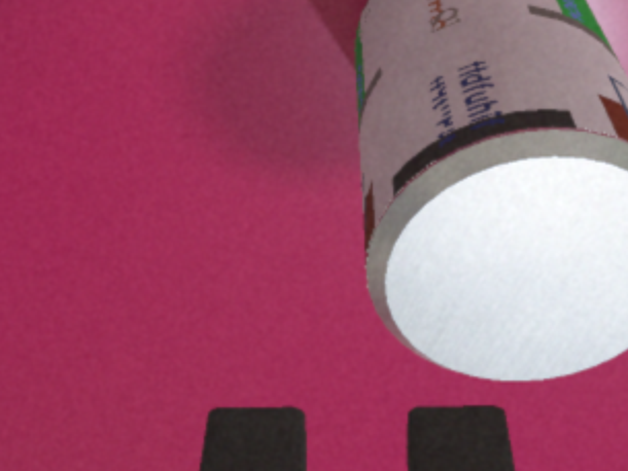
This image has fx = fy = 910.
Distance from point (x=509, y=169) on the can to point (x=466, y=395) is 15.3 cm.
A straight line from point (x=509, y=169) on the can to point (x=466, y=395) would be 15.3 cm long.
